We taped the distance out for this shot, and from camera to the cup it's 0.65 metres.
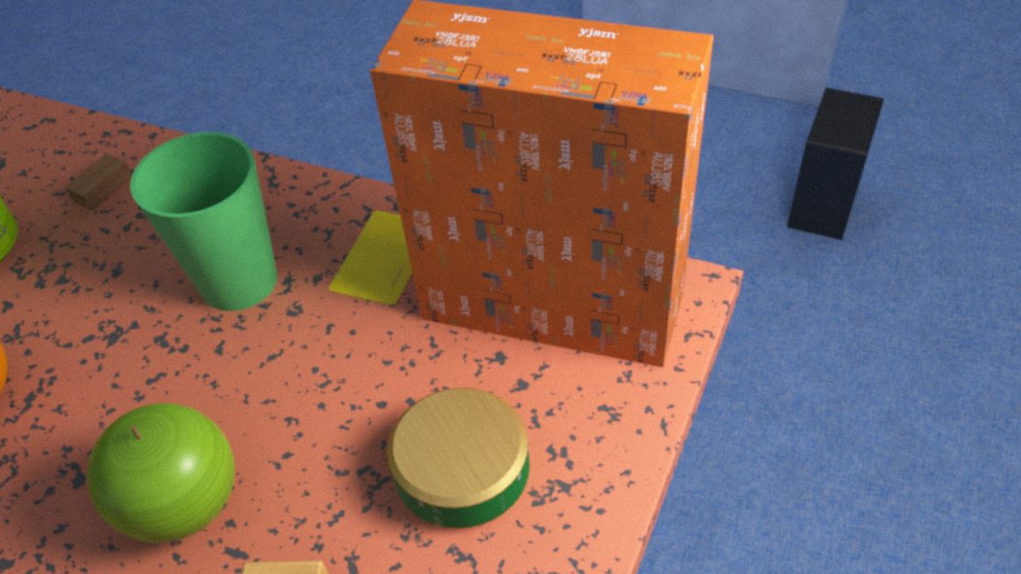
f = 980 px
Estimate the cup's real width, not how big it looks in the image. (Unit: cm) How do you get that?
Distance = 65.0 cm (as stated)
Endpoints: (170, 251), (260, 188)
Size in the image = sqrt((260 - 170)^2 + (251 - 188)^2) = 110 px
True size = distance * size in the image / focal length = 65.0 * 110 / 980 = 7.3 cm
